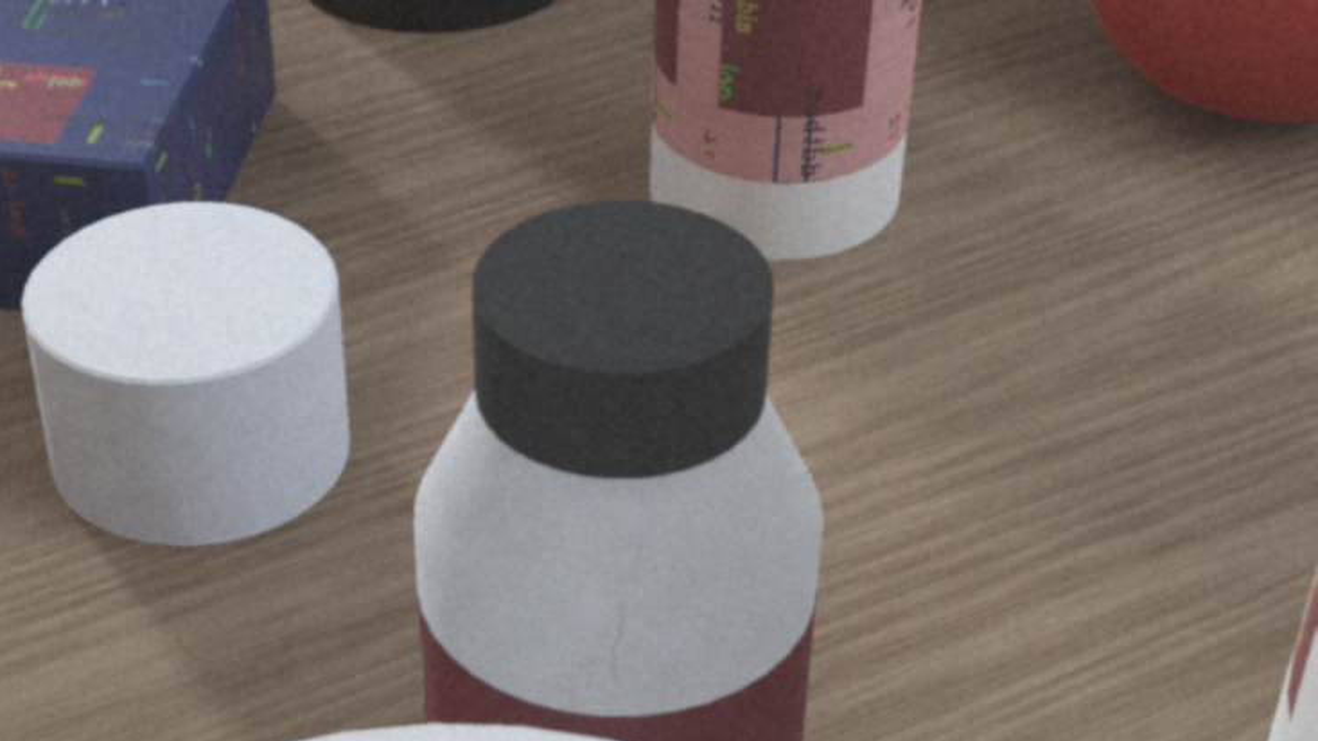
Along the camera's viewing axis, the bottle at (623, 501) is 9.6 inches out.
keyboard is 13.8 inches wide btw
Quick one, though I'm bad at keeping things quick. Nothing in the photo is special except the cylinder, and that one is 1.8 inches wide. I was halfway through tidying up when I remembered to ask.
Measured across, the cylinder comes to 1.8 inches.
